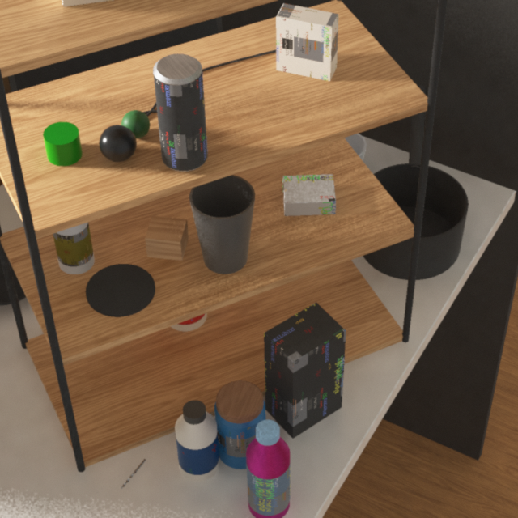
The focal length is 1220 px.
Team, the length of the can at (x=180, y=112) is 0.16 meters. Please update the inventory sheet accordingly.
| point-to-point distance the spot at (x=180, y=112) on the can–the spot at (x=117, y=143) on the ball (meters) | 0.11 |
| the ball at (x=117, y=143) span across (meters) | 0.05 |
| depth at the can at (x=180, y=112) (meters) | 1.54 |
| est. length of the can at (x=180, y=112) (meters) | 0.16 |
